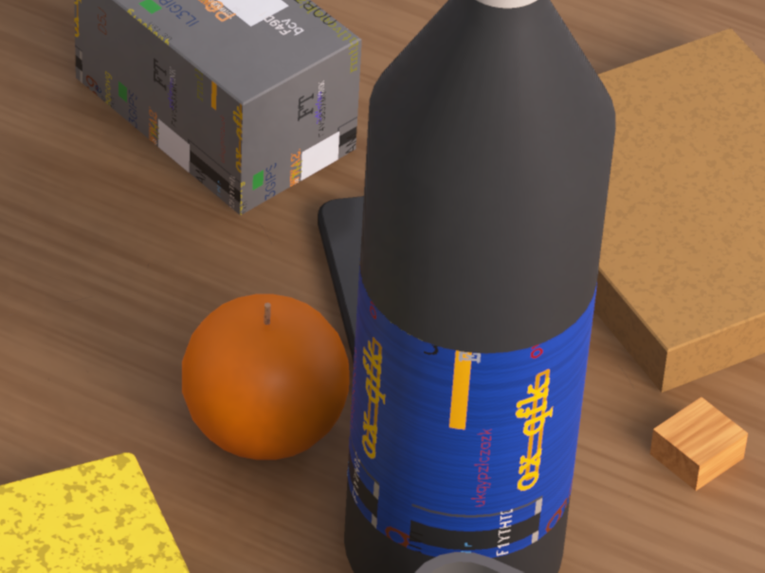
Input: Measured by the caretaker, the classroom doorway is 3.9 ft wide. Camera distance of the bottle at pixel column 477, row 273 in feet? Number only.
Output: 4.1
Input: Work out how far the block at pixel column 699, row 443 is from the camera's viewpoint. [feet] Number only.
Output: 4.7
